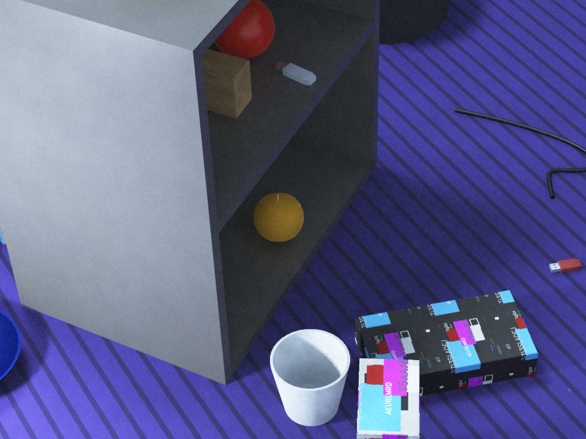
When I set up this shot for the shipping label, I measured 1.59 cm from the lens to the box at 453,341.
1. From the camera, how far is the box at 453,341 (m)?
Roughly 1.59 m. The 1.59 cm figure must have the wrong number or unit.
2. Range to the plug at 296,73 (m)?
1.6 m.
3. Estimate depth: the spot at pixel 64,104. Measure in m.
1.41 m.
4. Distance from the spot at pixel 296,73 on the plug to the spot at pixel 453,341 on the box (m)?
0.36 m.
